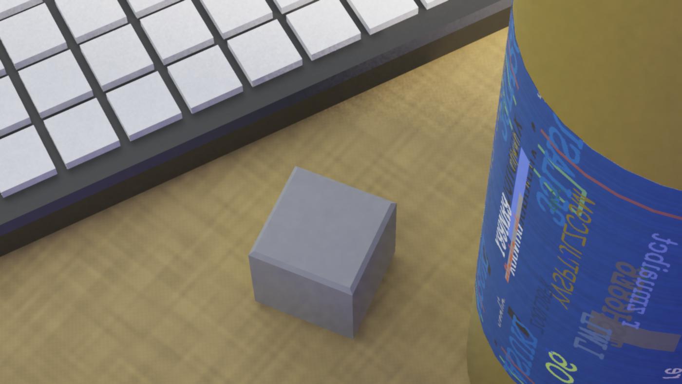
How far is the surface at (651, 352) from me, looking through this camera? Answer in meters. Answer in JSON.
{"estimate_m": 0.302}
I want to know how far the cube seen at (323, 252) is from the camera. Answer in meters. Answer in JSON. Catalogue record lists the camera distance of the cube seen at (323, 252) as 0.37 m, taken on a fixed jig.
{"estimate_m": 0.37}
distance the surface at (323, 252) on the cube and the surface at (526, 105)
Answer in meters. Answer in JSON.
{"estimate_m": 0.12}
